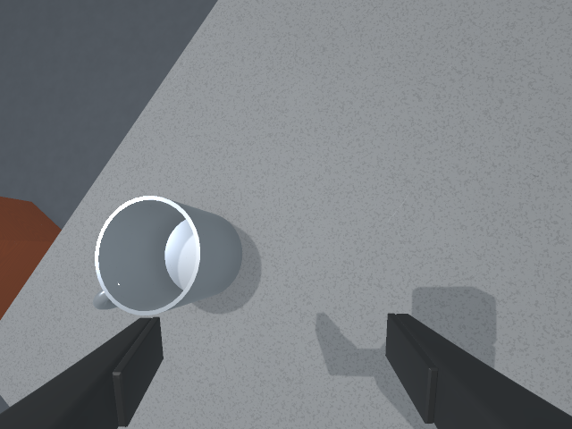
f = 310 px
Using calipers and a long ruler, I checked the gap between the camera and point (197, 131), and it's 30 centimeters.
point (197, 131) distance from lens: 30 centimeters.
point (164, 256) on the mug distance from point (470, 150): 28 centimeters.
